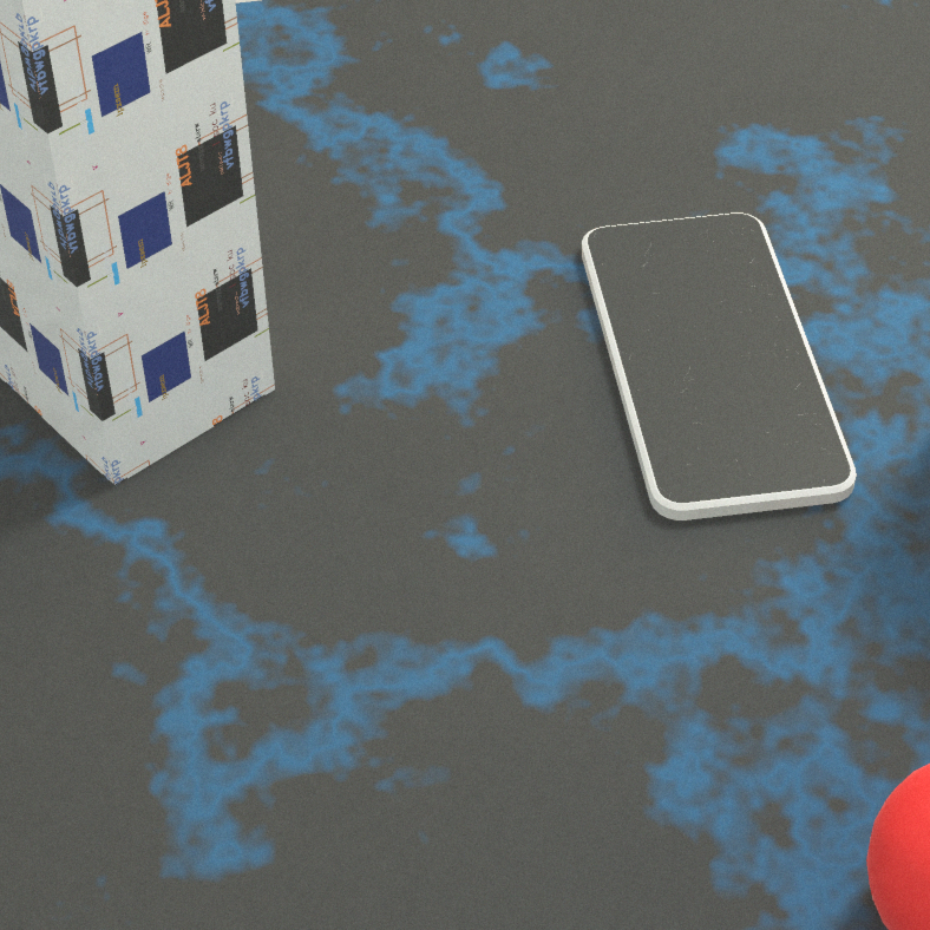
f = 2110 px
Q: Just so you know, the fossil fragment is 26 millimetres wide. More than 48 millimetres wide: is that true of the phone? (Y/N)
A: Y.
